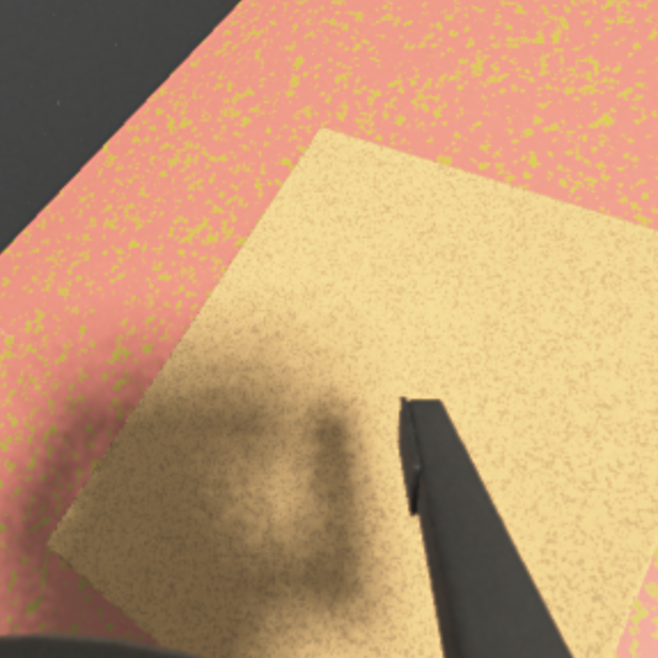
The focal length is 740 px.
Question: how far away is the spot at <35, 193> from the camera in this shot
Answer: 670 millimetres.

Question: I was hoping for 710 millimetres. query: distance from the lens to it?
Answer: 670 millimetres.

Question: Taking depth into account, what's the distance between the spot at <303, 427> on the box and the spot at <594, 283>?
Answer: 75 millimetres.

